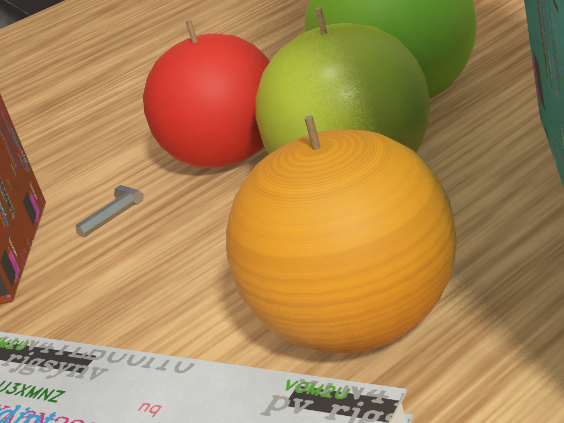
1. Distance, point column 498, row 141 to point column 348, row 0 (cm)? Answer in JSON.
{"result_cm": 8.7}
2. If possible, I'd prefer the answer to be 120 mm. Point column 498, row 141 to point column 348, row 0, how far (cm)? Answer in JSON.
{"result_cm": 8.7}
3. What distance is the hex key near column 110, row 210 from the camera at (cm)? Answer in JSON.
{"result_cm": 43.4}
